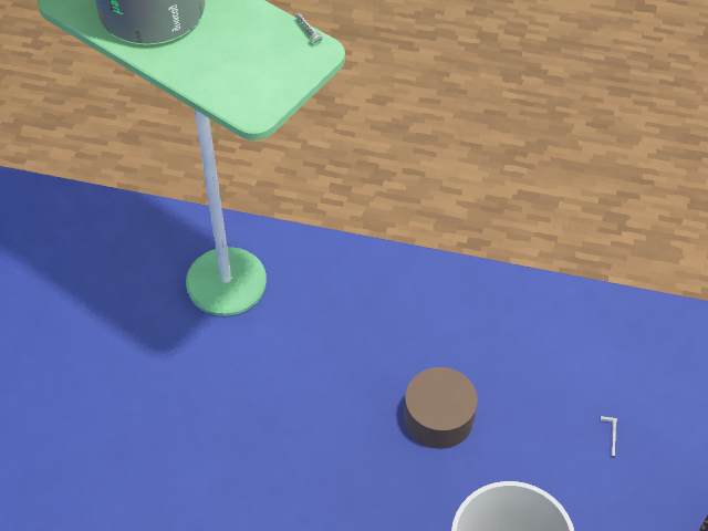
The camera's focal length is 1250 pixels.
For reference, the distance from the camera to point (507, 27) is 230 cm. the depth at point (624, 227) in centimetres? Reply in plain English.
It's 203.7cm away.

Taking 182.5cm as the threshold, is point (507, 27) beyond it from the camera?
Yes.

